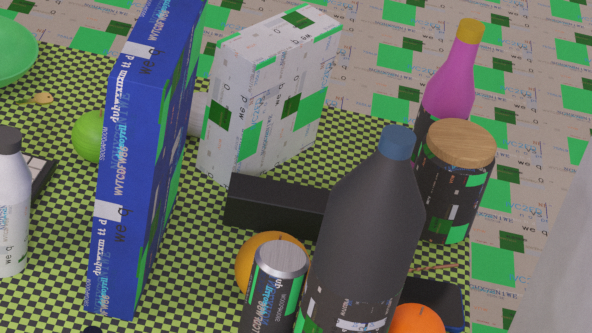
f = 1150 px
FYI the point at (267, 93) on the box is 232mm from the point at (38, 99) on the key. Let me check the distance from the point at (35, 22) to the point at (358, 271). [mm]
It comes to 1421mm.

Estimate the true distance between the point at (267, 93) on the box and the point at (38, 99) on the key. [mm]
I get 232mm.

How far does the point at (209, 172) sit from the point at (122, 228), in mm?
214mm

